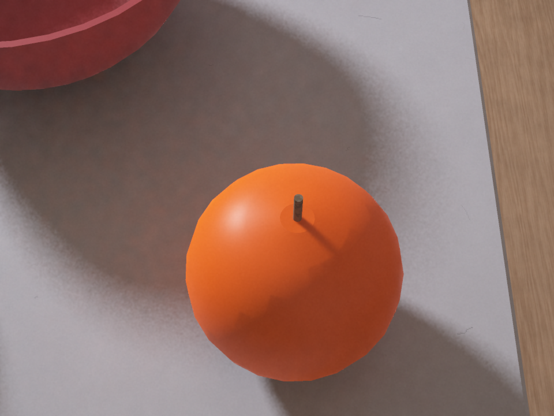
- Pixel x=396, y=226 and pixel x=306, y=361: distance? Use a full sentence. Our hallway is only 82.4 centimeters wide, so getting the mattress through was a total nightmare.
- From pixel x=396, y=226 to pixel x=306, y=361 it is 8.7 centimeters.
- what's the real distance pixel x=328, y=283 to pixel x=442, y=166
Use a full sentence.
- Pixel x=328, y=283 and pixel x=442, y=166 are 11.4 centimeters apart.
